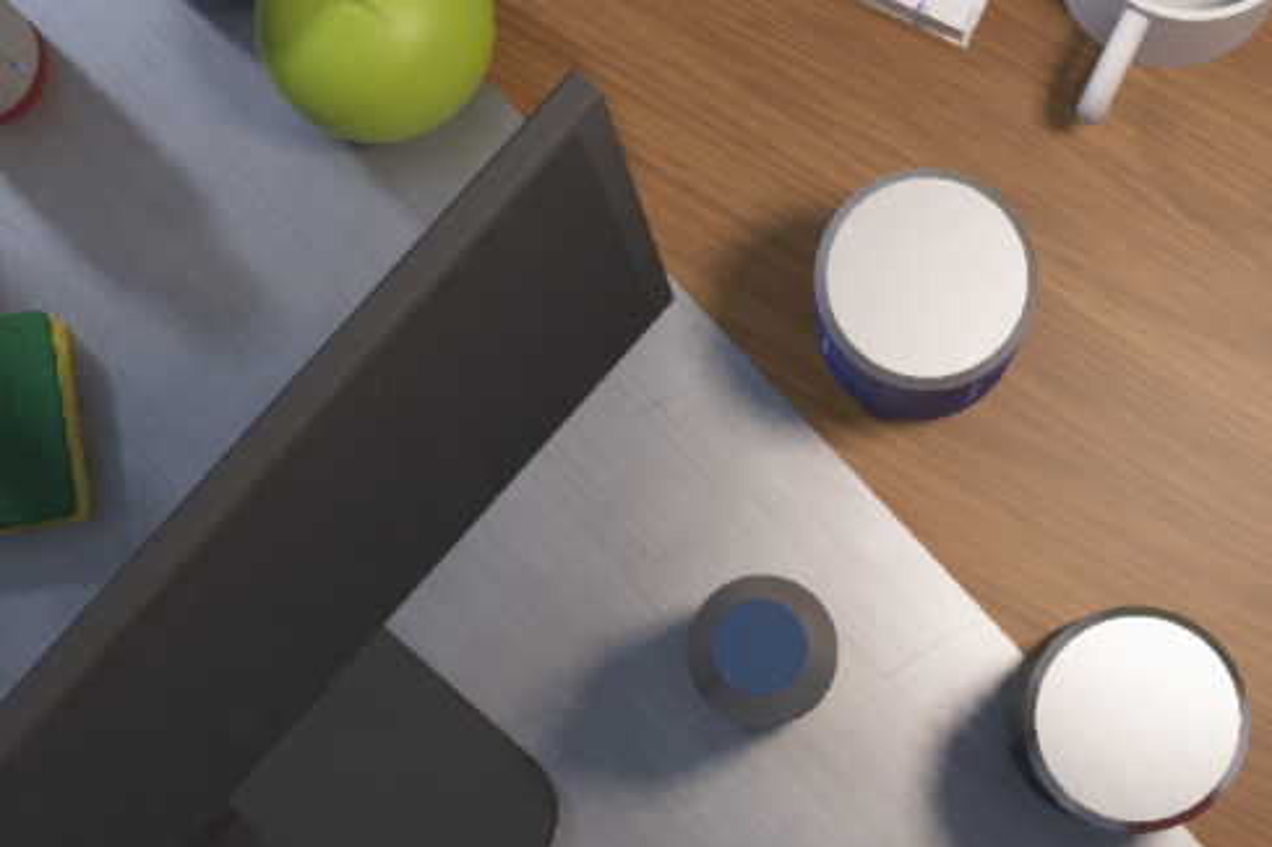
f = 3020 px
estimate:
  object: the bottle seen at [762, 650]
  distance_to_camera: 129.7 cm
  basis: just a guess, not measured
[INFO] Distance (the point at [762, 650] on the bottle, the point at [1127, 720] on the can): 12.5 cm
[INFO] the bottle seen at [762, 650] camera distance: 94 cm
